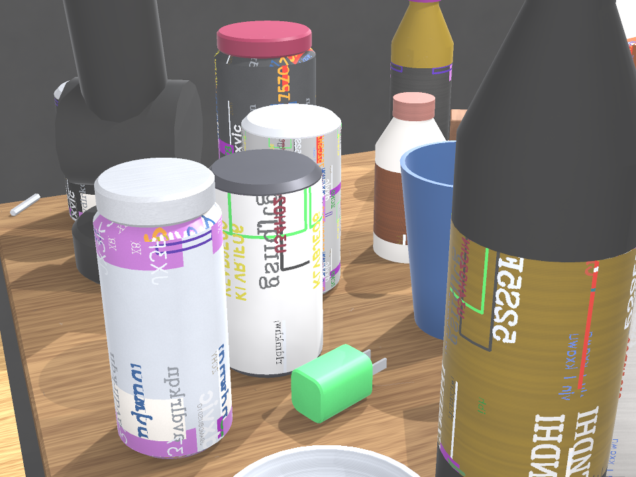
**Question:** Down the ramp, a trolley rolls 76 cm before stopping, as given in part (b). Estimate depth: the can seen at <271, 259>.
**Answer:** 49.5 cm

